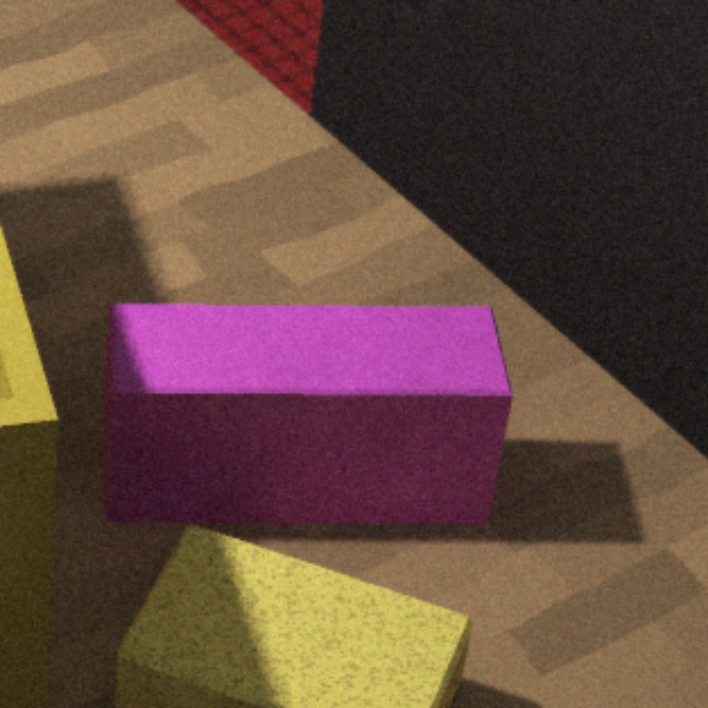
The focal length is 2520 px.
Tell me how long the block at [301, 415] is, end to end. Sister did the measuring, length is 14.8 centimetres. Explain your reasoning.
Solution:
Physical size ≈ 14.8 cm (as stated)
So the length is 14.8 cm.
